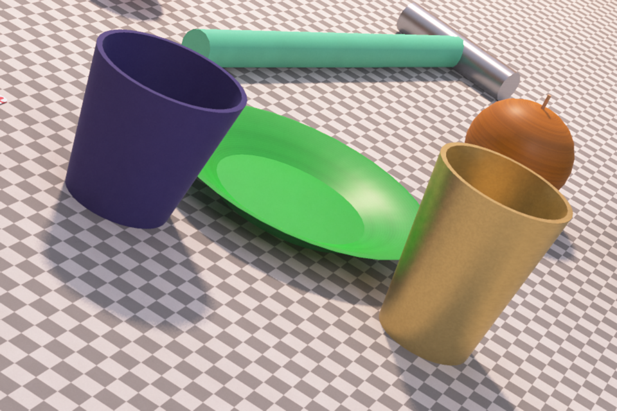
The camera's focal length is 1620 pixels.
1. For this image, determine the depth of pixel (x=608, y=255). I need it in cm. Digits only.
107.4
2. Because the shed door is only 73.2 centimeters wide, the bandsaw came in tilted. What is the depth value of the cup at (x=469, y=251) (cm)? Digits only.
79.3
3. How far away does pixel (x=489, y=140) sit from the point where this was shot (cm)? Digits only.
104.1
